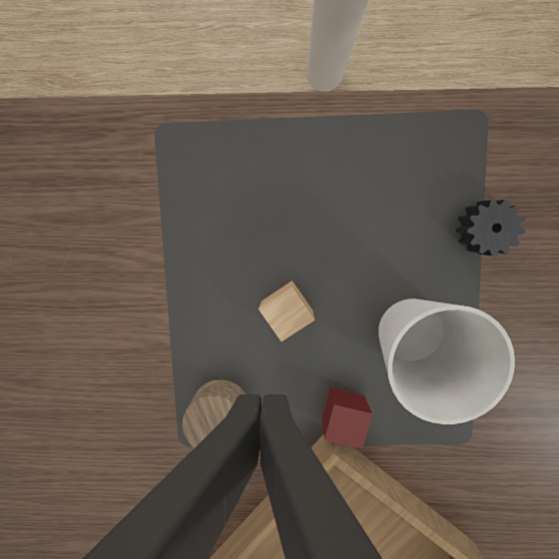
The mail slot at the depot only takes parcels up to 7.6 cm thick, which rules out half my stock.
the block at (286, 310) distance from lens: 31 cm
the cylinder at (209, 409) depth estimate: 33 cm
